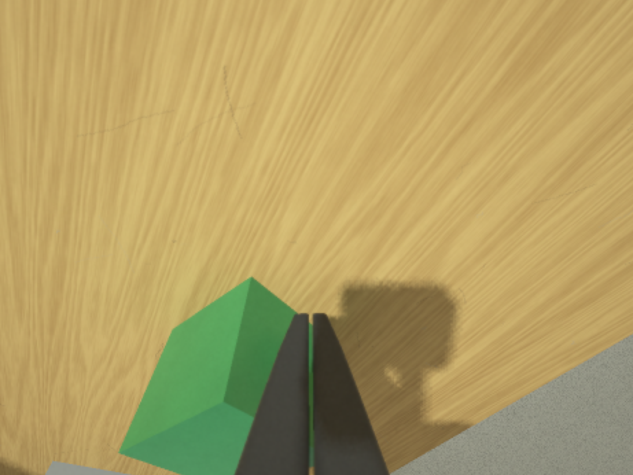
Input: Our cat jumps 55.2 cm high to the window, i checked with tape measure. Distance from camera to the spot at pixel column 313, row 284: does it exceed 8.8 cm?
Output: yes
